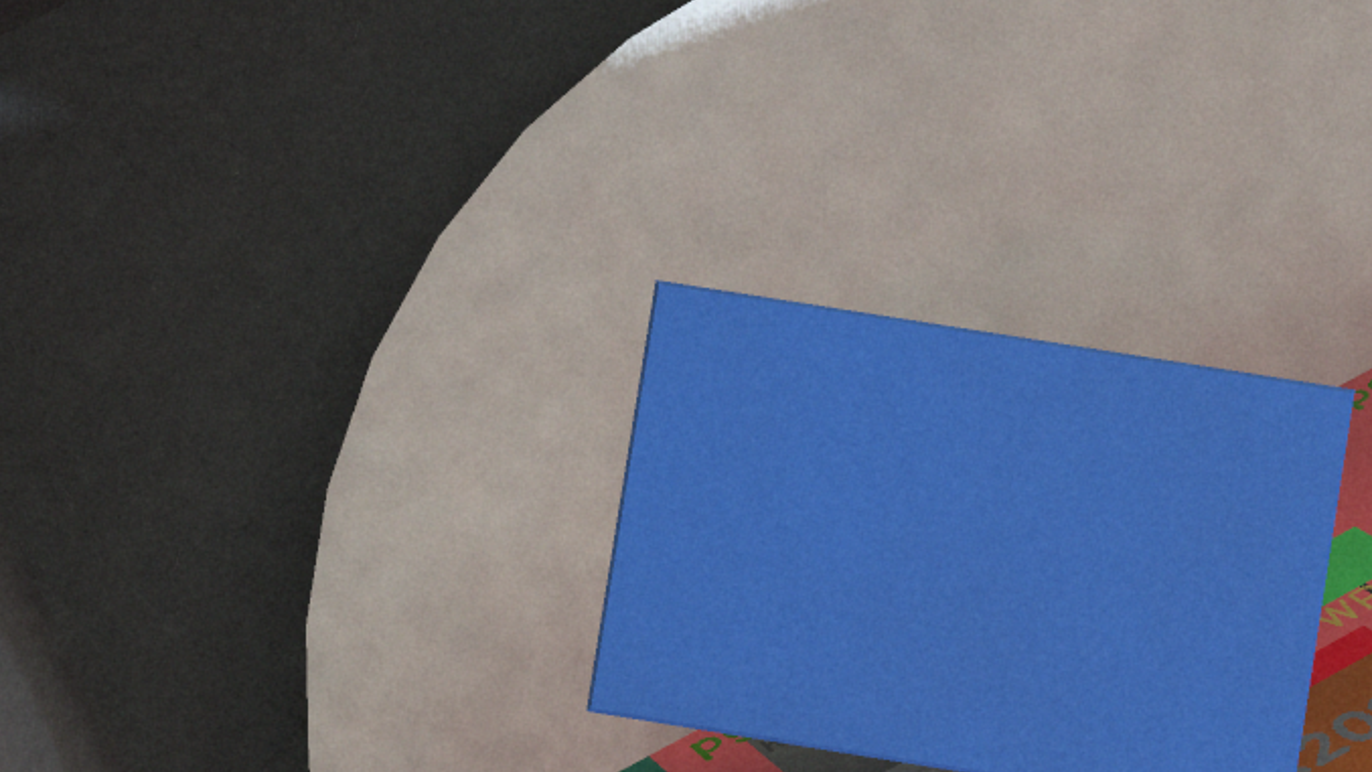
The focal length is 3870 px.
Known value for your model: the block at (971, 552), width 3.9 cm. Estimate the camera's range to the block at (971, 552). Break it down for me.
True span = 3.9 cm (as stated)
Edges: (937, 766), (1006, 336)
Span in pixels = √((1006 − 937)² + (766 − 336)²) = 436 px
Distance from the camera = focal length × true span / span in pixels = 3870 × 3.9 / 436 = 34.6 cm
